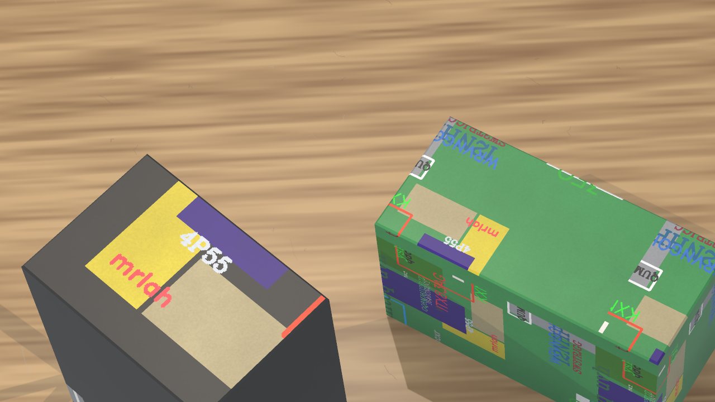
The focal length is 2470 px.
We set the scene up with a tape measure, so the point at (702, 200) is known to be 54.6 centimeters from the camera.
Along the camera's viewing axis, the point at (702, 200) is 54.6 centimeters out.
